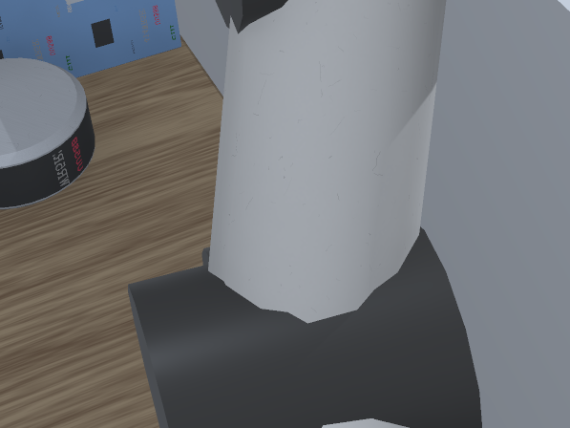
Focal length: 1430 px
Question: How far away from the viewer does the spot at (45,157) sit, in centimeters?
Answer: about 69.7 centimeters

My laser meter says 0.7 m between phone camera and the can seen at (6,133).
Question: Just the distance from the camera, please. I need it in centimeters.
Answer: 70 centimeters

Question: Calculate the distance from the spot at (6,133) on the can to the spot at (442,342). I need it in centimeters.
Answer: about 44.3 centimeters

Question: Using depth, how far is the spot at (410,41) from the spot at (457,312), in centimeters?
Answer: about 5.7 centimeters

